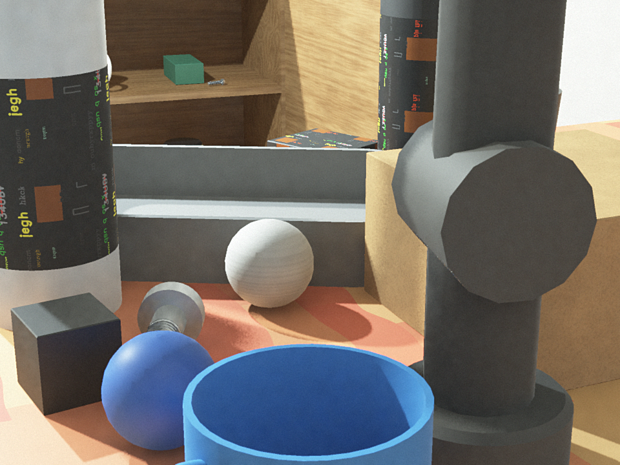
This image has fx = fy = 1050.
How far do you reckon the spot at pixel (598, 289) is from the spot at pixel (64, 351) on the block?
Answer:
Around 28 cm
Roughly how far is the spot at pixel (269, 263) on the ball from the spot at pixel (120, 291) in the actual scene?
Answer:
Around 11 cm
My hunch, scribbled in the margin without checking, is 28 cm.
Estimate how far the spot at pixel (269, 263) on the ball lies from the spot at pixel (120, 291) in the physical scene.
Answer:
Around 11 cm
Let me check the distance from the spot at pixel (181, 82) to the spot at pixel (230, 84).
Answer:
Around 9 cm
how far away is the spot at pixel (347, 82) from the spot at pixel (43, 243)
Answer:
Around 111 cm
